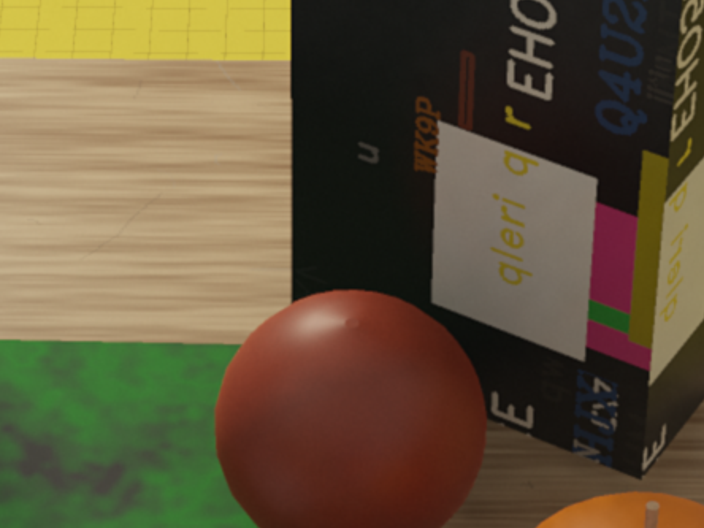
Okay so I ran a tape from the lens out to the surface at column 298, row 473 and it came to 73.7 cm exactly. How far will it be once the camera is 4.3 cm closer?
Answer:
69.4 cm
